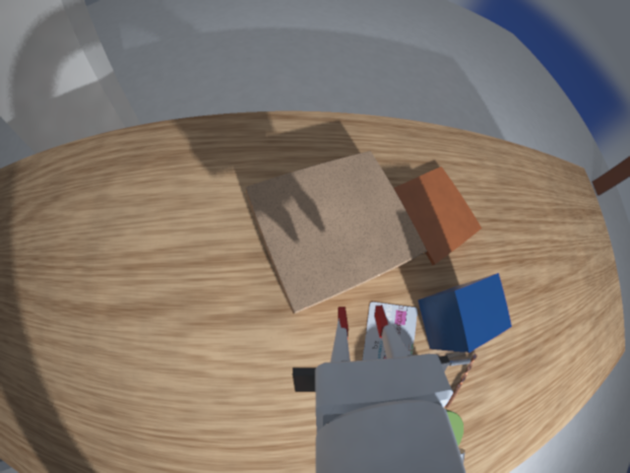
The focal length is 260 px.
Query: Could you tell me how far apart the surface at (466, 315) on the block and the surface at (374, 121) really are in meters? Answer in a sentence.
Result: The direct distance between the surface at (466, 315) on the block and the surface at (374, 121) works out to 0.273 m.
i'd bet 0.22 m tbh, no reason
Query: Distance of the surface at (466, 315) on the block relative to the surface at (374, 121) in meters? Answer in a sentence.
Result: The 3D distance between the surface at (466, 315) on the block and the surface at (374, 121) comes to 0.273 m.
